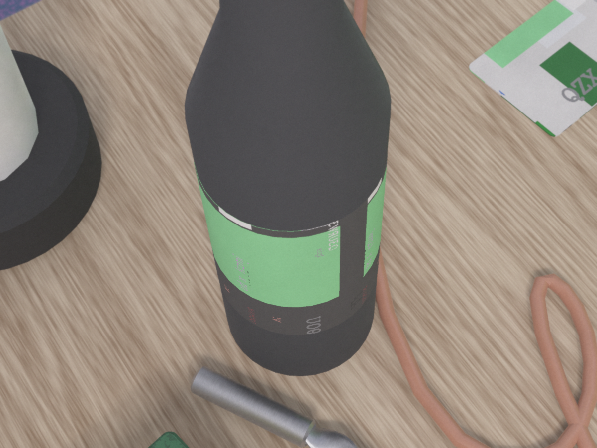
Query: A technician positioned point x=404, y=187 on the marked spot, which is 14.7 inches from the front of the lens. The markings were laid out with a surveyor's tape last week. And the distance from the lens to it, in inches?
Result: 14.7
